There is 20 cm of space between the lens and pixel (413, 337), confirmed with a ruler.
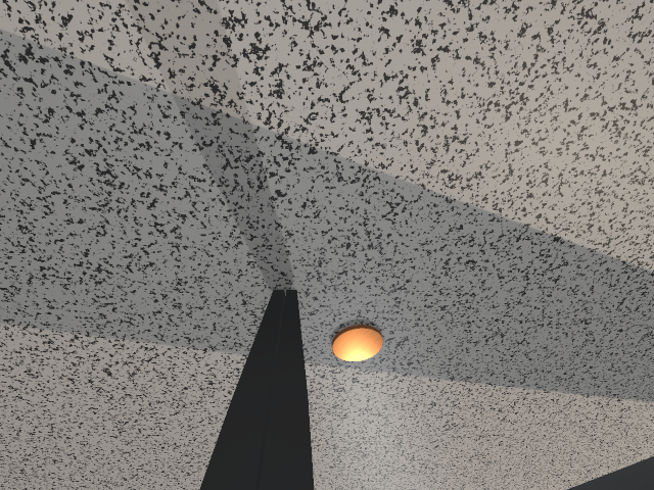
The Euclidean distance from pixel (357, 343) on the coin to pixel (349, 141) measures 11.6 cm.
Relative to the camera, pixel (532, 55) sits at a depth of 11.7 cm.
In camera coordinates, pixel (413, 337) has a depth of 20 cm.
